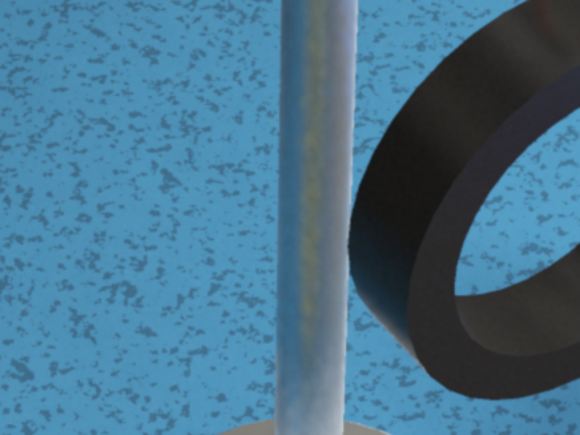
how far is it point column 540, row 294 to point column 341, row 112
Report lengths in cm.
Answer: approximately 8.4 centimeters
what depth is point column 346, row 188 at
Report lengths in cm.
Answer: approximately 85.8 centimeters
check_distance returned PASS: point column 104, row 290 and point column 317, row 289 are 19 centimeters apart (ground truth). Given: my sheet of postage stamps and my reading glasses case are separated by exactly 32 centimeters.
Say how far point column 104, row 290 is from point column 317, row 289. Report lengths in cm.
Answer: 19 centimeters
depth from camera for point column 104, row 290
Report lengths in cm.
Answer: approximately 106.7 centimeters
